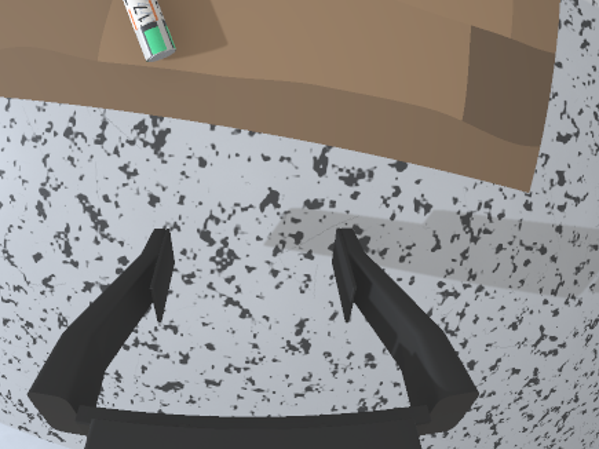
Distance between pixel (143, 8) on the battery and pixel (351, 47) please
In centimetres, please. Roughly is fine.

I'd say 9cm.

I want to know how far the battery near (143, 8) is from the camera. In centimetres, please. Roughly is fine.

15cm, roughly.

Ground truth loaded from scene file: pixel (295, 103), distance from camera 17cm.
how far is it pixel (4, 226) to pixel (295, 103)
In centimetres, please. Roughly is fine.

It comes to 17cm.

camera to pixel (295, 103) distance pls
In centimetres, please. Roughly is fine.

The camera is 17cm from pixel (295, 103).

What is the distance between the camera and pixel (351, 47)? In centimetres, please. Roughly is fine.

It's 16cm away.

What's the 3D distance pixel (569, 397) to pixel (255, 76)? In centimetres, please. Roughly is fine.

It comes to 30cm.

